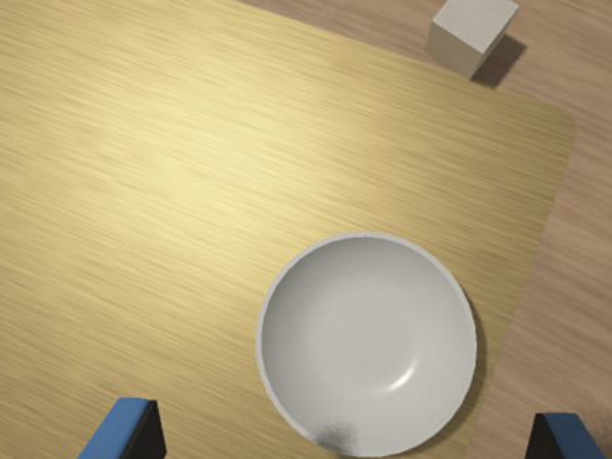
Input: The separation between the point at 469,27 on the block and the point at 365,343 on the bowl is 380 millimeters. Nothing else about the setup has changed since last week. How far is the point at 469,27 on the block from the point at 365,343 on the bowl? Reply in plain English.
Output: 380 millimeters, as you mentioned.
